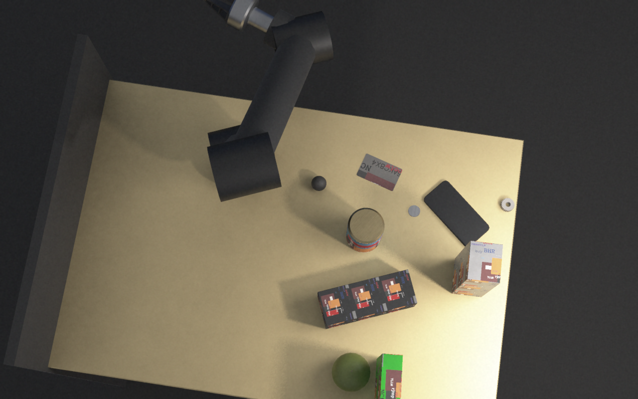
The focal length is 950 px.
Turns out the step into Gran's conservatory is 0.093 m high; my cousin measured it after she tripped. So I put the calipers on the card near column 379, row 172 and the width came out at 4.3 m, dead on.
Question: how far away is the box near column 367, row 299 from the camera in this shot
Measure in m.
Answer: 1.91 m.

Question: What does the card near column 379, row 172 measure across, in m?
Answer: I think there's been a mix-up: it looks like 0.05 m, not 4.3 m.

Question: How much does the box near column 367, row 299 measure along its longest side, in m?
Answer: 0.19 m.

